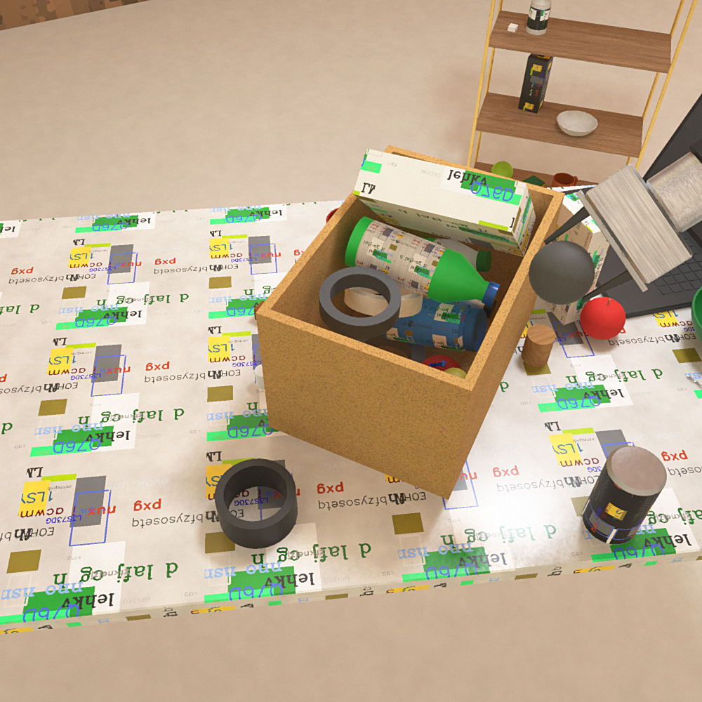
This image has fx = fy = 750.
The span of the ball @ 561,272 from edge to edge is 2.5 in.
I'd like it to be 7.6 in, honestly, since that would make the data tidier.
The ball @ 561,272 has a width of 2.5 in.
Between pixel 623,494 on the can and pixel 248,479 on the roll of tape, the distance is 17.5 in.
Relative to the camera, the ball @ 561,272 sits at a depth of 29.5 in.
